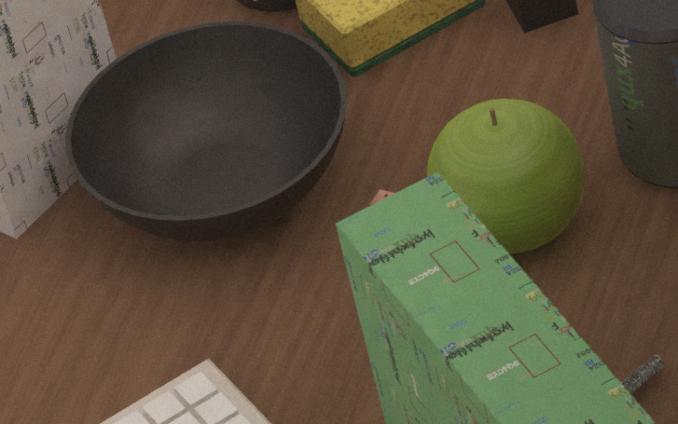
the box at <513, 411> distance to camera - 1.7 m
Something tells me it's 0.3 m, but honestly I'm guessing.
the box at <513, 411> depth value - 1.7 m
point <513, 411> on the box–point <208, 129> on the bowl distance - 0.4 m
